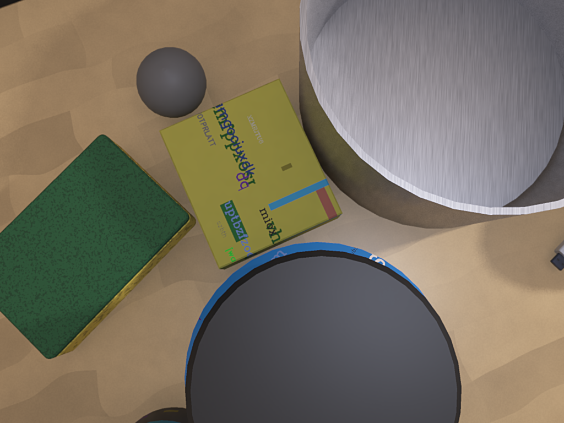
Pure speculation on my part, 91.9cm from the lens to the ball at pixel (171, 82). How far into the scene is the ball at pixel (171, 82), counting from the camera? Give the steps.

Actual size ≈ 3.8 cm
Endpoints: (136, 82), (206, 82)
Size in the image = 206 - 136 = 70 px
Focal length ≈ 520 px
Depth = focal length · actual size / size in the image = 520 · 3.8 / 70 = 28.2 cm
